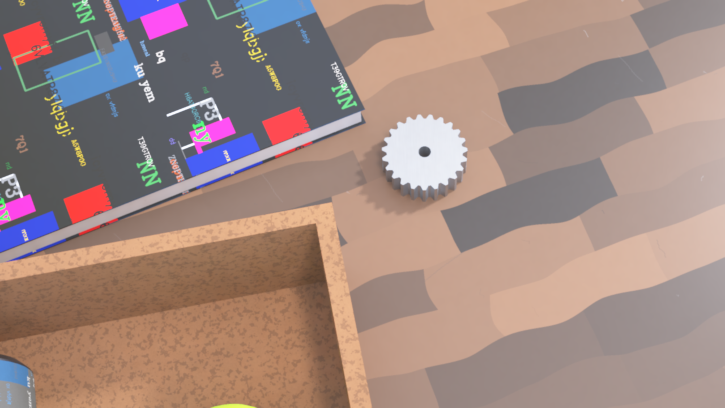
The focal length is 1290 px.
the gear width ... 4.5 centimetres
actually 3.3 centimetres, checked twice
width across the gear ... 3.3 centimetres
